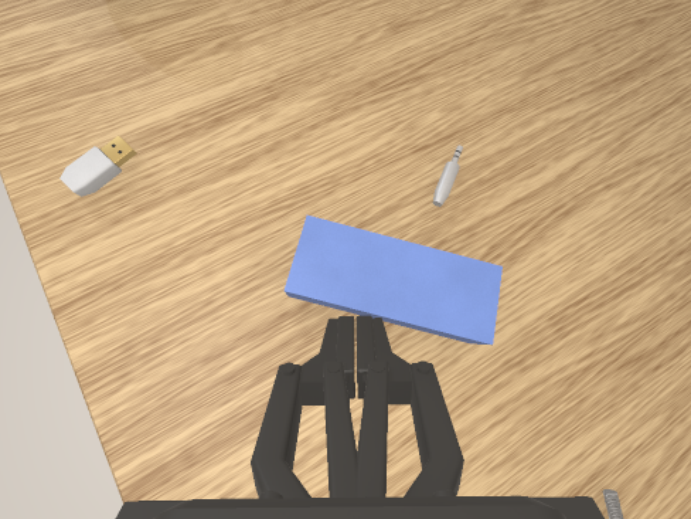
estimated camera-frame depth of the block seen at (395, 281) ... 159 millimeters
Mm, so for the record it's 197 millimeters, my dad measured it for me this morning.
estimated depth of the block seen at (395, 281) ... 197 millimeters
